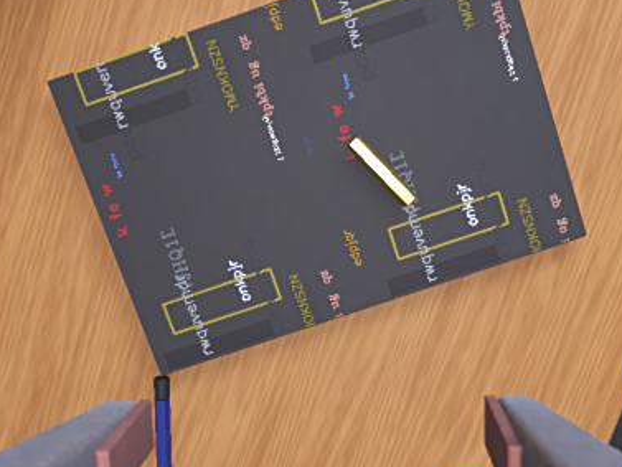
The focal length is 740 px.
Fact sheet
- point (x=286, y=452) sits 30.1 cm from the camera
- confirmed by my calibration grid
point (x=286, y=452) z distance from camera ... 30.1 cm
